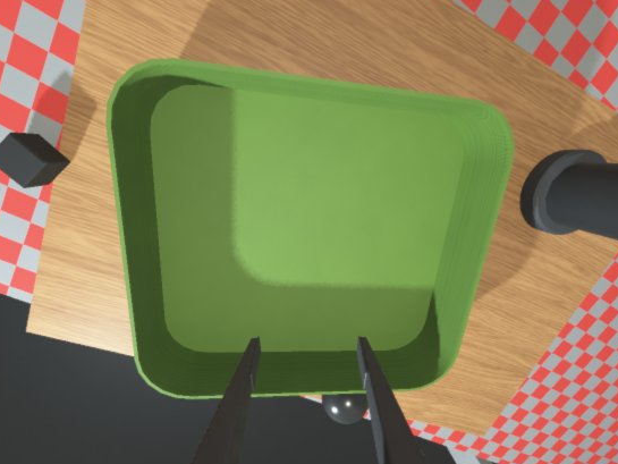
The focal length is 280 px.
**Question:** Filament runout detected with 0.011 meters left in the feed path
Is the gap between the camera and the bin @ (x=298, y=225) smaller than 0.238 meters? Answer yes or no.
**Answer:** no

